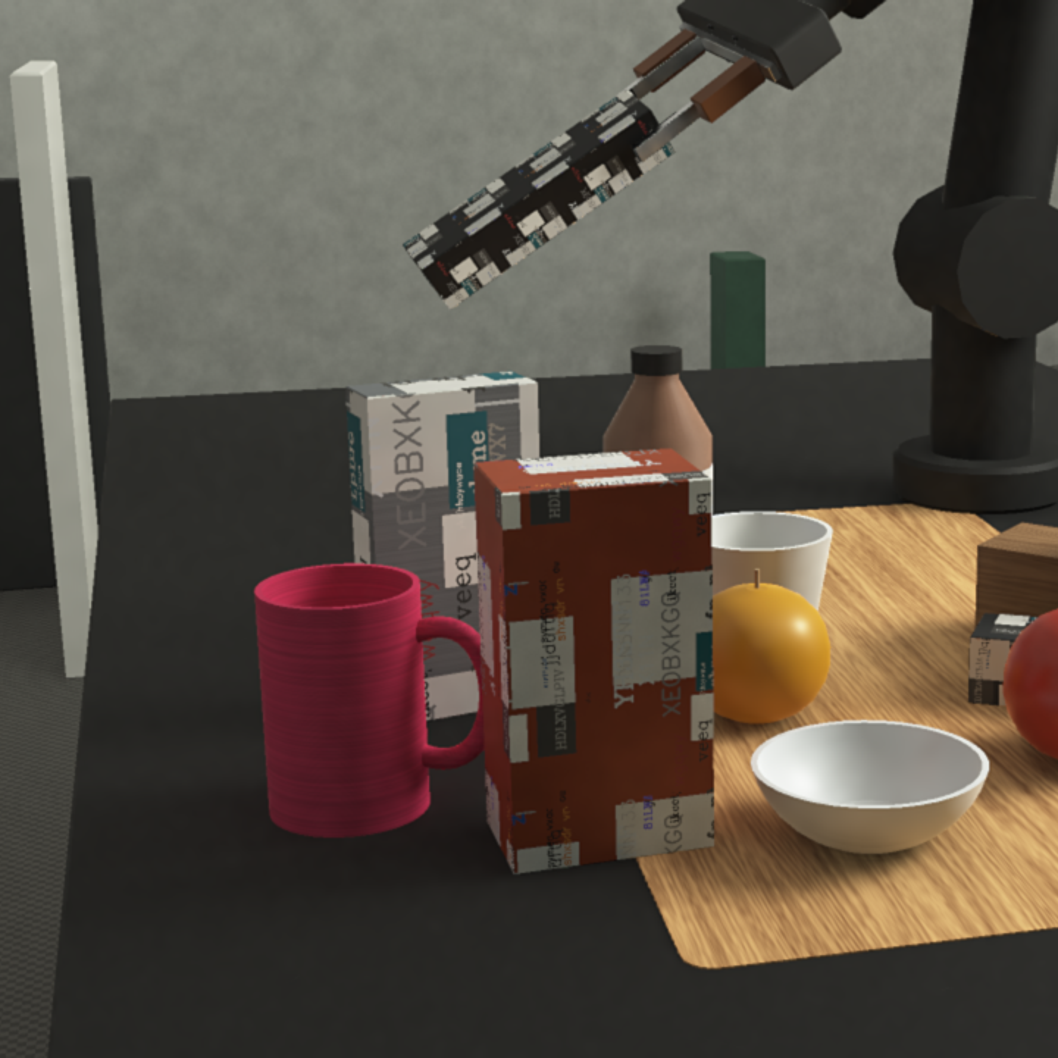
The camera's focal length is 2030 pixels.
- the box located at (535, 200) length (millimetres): 186
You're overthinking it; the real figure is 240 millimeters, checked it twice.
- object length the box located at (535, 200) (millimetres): 240
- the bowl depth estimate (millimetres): 1244
